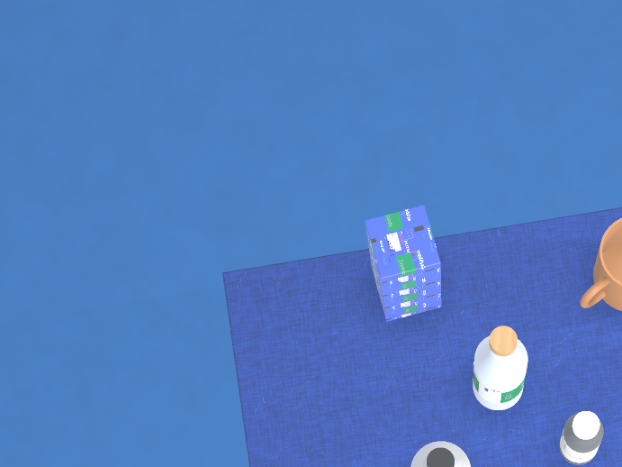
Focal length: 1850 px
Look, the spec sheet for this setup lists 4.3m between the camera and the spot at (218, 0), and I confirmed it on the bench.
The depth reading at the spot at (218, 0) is 4.3m.
